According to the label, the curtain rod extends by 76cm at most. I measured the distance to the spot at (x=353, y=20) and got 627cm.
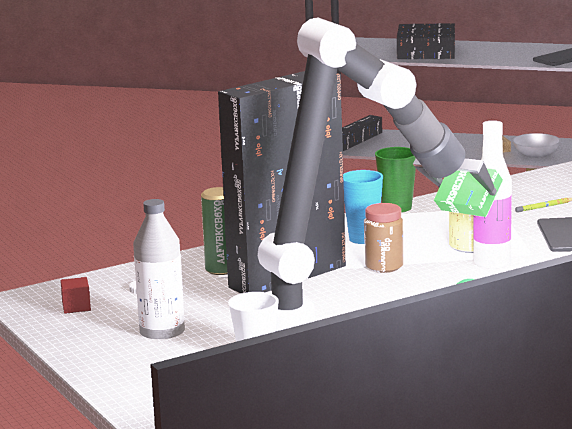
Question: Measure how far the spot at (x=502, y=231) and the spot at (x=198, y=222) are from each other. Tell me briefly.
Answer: The 3D distance between the spot at (x=502, y=231) and the spot at (x=198, y=222) comes to 253cm.

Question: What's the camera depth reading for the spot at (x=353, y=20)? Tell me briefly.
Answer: The spot at (x=353, y=20) has a depth from the camera of 627cm.

